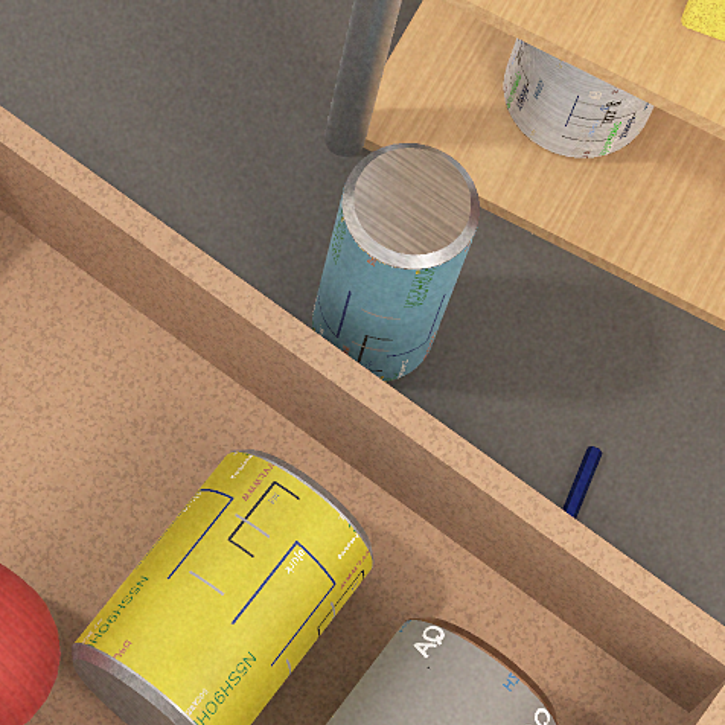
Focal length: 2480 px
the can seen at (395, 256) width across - 5.1 cm
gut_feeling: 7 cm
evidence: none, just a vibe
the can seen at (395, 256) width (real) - 5.1 cm
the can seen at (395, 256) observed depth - 94.3 cm
